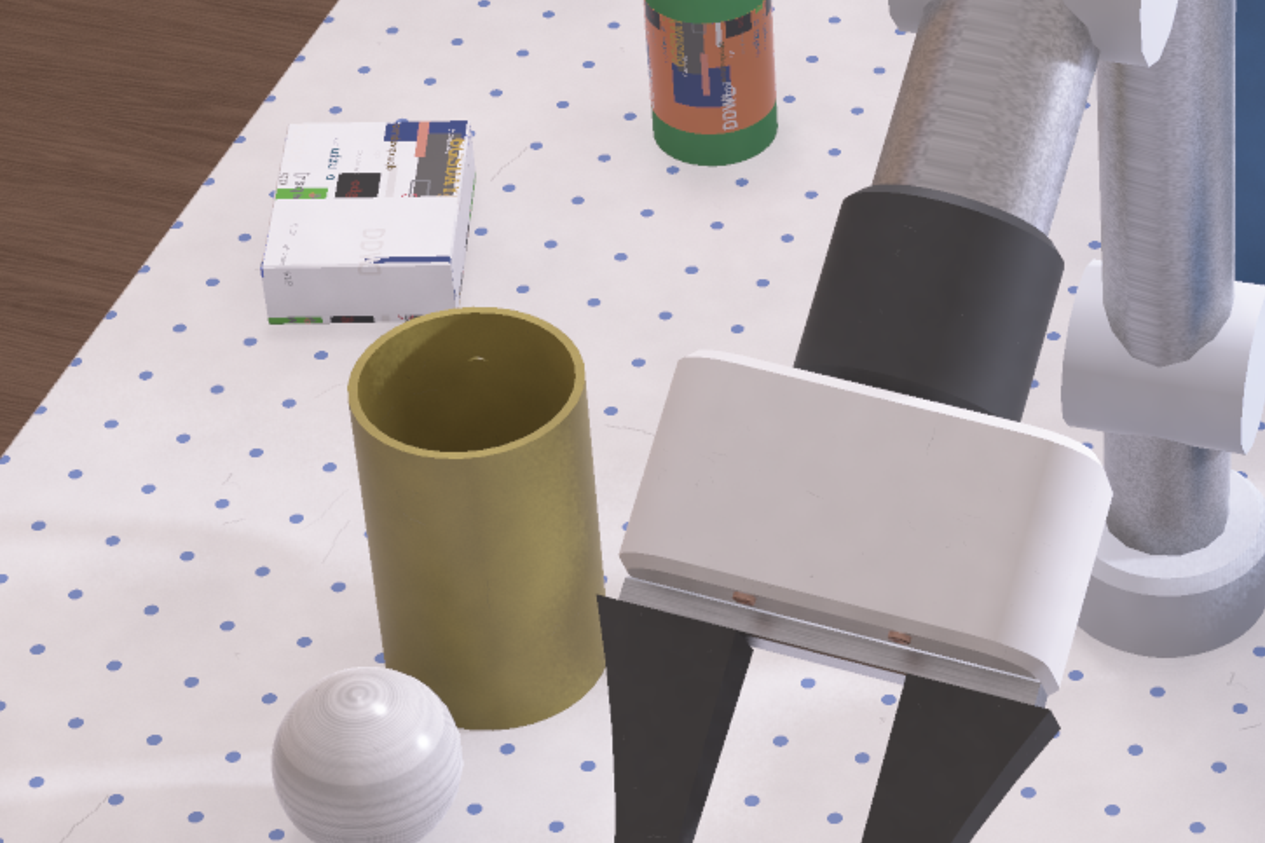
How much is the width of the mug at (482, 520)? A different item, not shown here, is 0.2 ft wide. Approx. 0.2 ft
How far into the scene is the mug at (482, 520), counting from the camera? Approx. 4.1 ft
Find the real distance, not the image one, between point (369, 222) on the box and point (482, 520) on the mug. Approx. 0.8 ft
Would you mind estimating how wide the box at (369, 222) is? Approx. 0.2 ft
